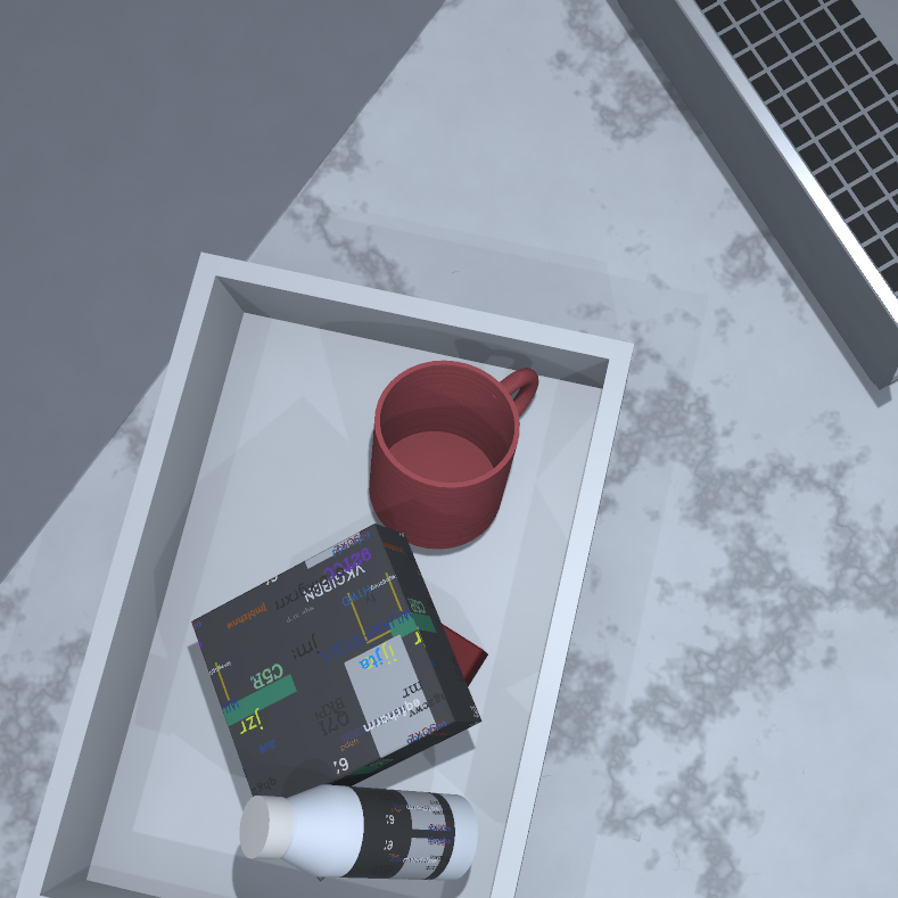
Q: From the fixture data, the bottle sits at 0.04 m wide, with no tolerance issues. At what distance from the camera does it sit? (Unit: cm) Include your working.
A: Physical size ≈ 4.0 cm (your figure)
Opposite edges: (355, 876), (361, 787)
Size in pixels = √((361 − 355)² + (876 − 787)²) = 89 px
Focal length ≈ 1340 px
Distance = focal length × physical size ÷ size in pixels = 1340 × 4.0 ÷ 89 = 60.2 cm
